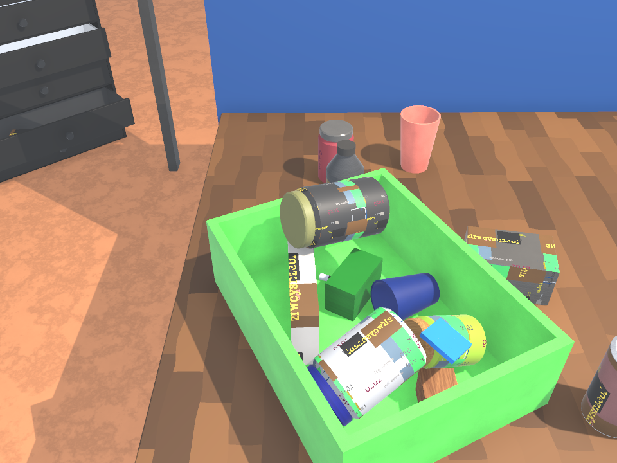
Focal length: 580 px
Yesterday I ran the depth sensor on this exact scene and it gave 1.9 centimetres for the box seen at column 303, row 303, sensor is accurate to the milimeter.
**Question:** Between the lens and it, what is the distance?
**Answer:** That 1.9 centimetres doesn't fit this picture. I'd estimate 73.5 centimetres.

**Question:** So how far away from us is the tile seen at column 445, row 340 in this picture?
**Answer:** 68.7 centimetres or so.

